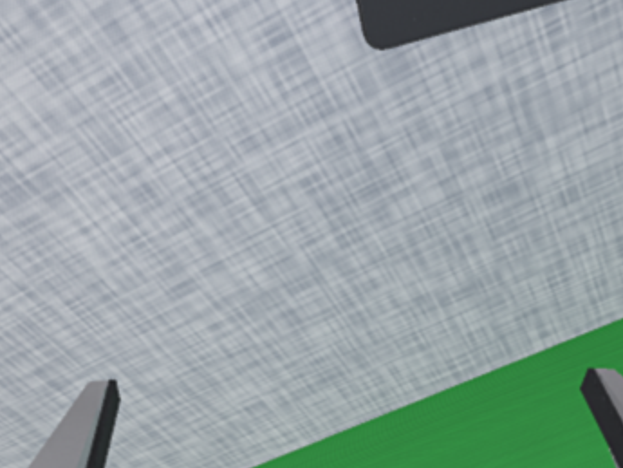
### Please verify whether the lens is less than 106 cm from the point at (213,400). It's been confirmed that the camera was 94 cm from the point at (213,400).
yes

